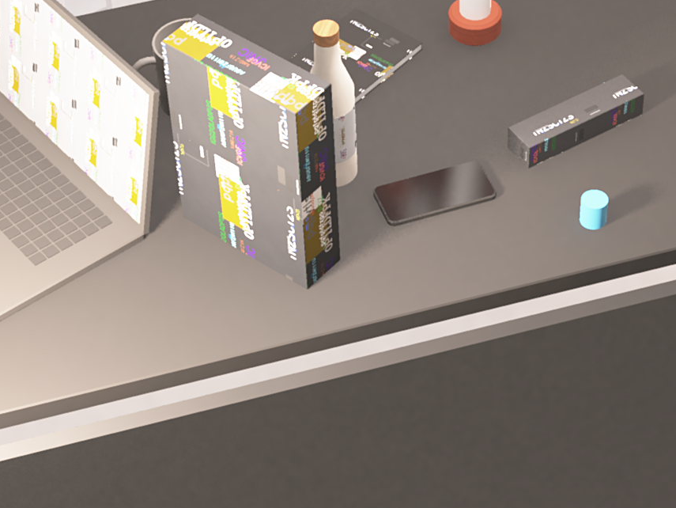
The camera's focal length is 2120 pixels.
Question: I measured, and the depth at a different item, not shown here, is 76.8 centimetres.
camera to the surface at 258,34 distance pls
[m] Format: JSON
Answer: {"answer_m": 2.84}

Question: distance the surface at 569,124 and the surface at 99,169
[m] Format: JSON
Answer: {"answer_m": 0.58}

